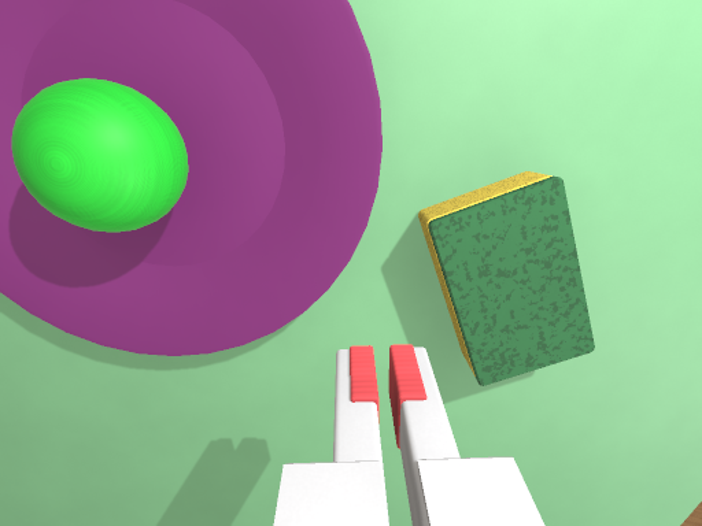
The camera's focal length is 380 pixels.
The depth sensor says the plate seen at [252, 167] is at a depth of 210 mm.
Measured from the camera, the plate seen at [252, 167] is 210 mm away.
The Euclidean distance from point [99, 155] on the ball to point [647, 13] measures 266 mm.
